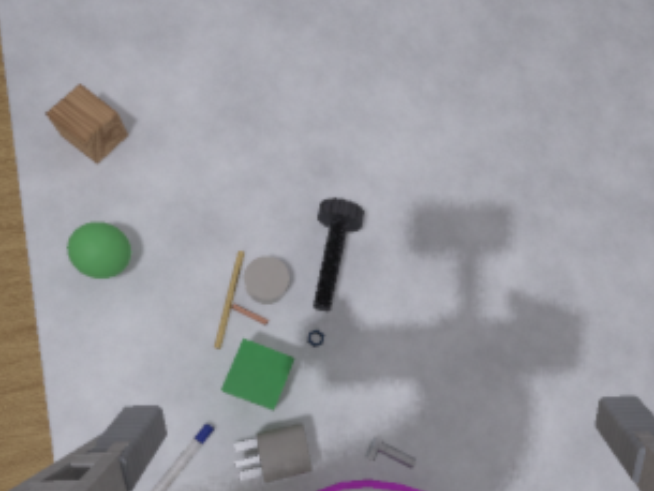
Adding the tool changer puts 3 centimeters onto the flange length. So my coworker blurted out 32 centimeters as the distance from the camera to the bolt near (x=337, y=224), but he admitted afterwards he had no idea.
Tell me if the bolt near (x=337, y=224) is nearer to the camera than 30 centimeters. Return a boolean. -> False
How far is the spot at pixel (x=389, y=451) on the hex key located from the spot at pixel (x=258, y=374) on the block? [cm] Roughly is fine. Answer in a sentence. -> Taking depth into account, the spot at pixel (x=389, y=451) on the hex key and the spot at pixel (x=258, y=374) on the block are 12 centimeters apart.
